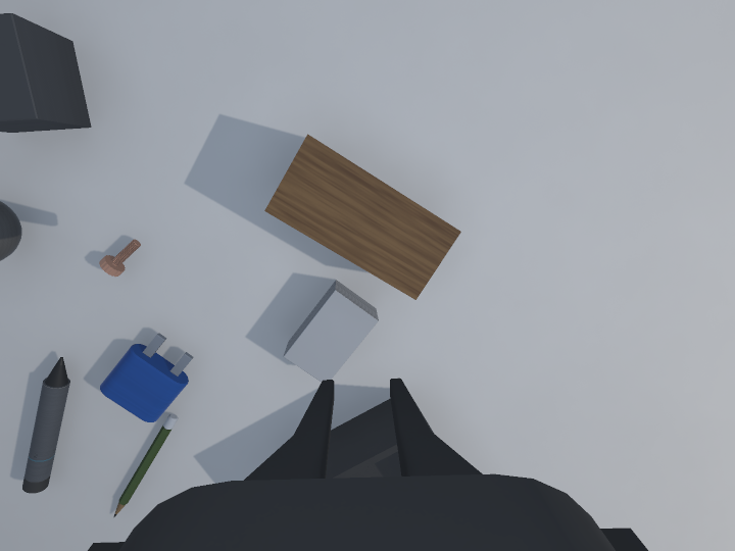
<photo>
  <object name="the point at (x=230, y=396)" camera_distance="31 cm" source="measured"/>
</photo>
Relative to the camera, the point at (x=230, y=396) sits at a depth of 31 cm.
